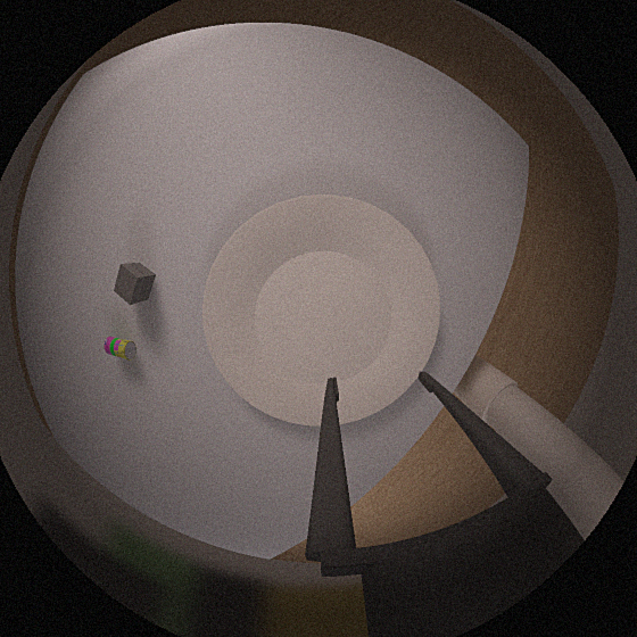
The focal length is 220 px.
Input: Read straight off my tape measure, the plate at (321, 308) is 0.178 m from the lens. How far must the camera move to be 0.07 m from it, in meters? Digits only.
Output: 0.108
